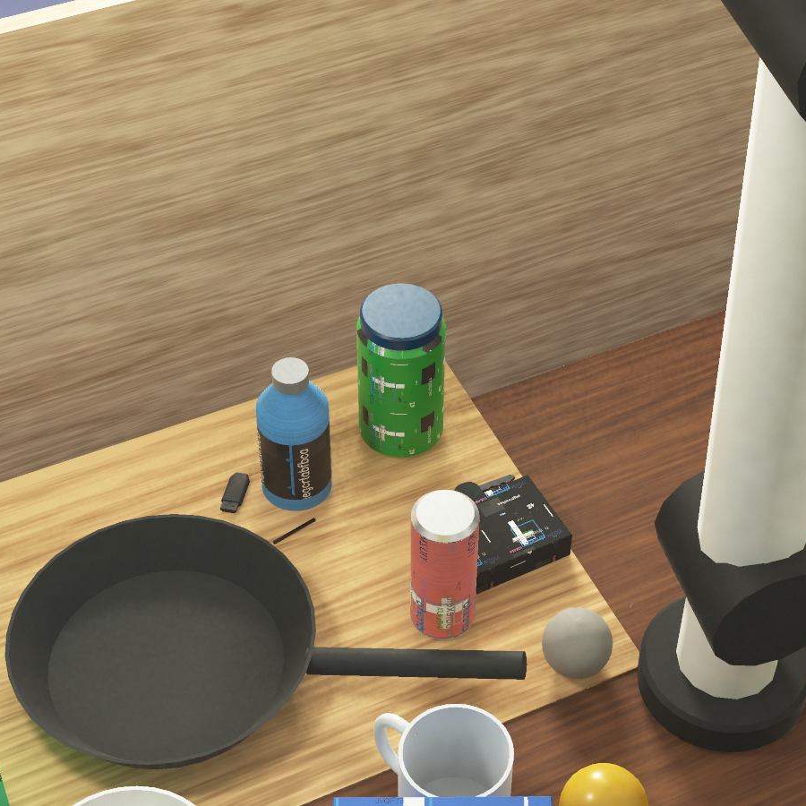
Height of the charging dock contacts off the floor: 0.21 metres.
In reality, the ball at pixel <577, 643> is 0.06 metres wide.
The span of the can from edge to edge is 0.05 metres.
